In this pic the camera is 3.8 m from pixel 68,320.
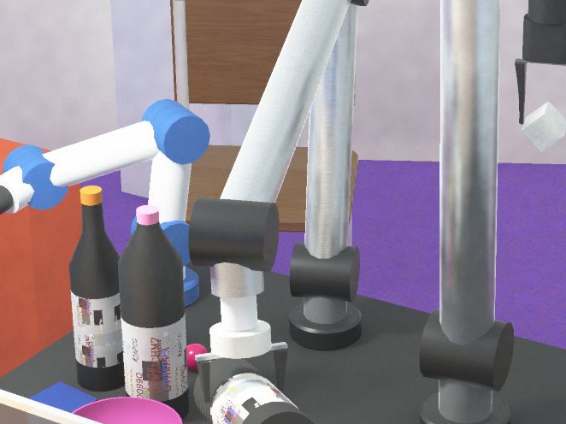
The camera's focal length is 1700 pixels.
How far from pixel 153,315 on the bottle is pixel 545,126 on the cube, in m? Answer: ~0.67 m
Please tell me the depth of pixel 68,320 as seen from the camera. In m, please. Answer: 3.8 m
